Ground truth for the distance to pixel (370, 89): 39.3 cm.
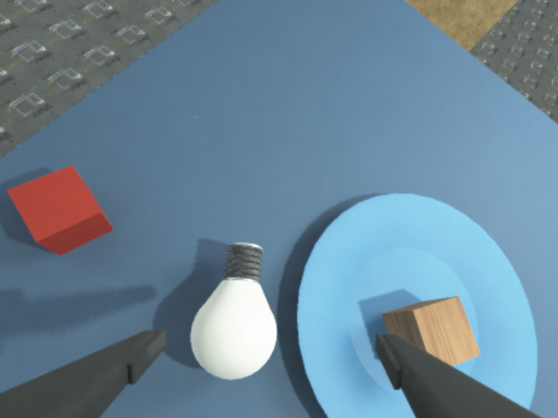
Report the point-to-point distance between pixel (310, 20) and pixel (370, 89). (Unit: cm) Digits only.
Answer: 11.3
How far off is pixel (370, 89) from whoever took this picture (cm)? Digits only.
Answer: 39.3
